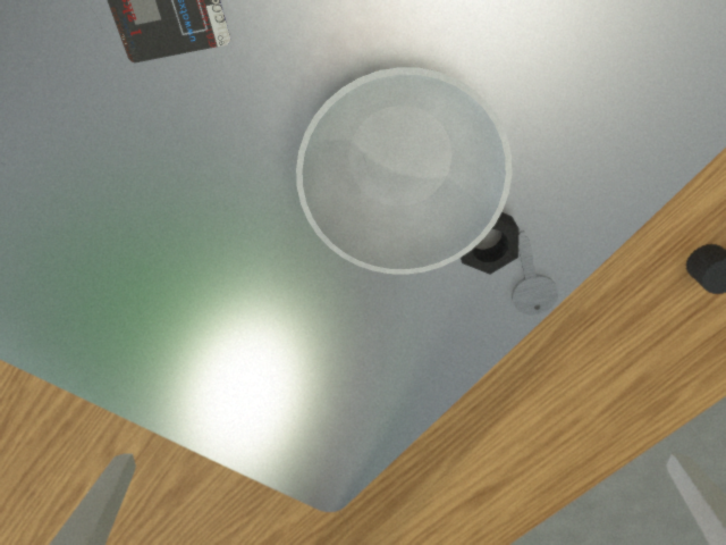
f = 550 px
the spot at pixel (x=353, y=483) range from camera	429 mm.
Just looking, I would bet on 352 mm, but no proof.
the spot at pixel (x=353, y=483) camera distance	429 mm.
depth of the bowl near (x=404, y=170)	301 mm.
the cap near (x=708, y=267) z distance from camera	312 mm.
